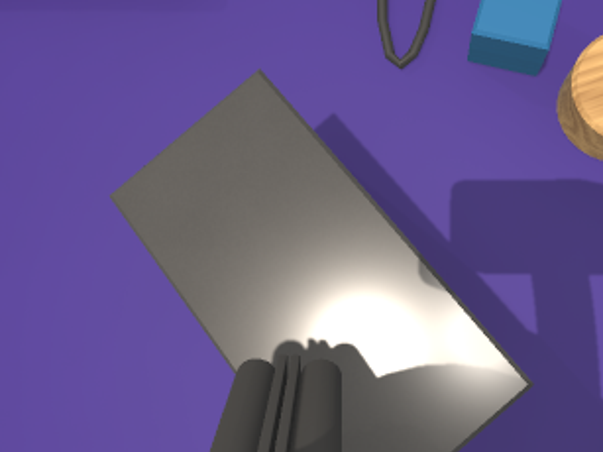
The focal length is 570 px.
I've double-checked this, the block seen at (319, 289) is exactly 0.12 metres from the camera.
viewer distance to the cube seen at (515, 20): 0.16 metres
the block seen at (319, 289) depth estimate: 0.12 metres
